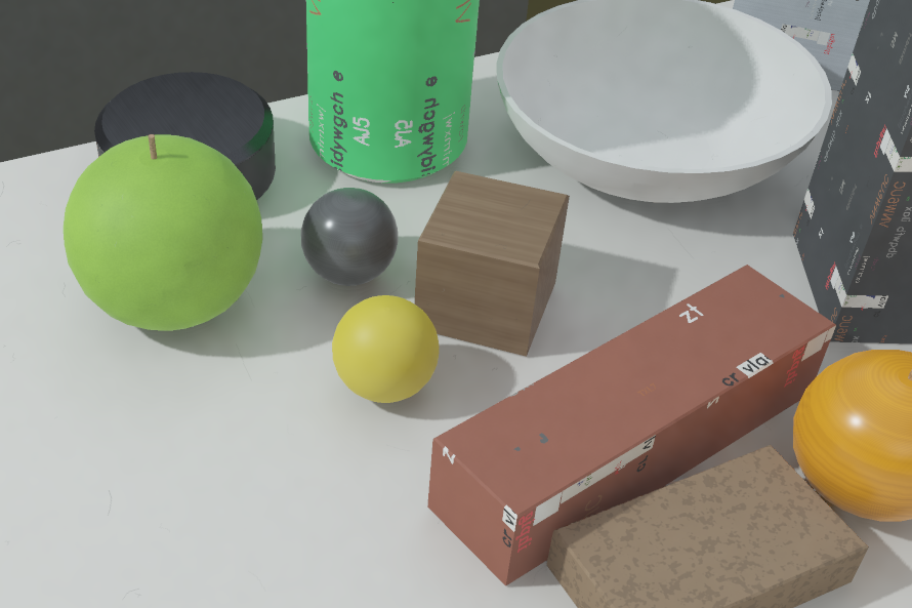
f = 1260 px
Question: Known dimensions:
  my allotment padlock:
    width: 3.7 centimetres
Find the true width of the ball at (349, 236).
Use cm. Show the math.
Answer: Depth ≈ 53.9 cm
Edge pixels: (301, 236), (397, 236)
Size in the image = 397 - 301 = 96 px
Actual size = depth · size in the image / focal length = 53.9 · 96 / 1260 = 4.1 cm
